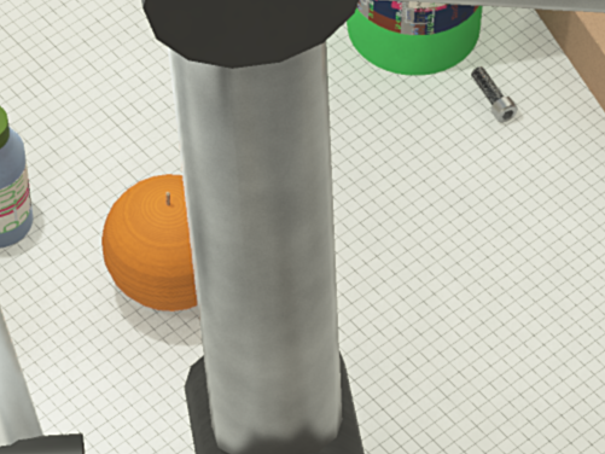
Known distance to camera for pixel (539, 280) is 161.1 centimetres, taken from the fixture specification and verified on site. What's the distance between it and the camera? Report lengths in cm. 161.1
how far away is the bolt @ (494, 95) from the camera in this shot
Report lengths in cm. 168.3
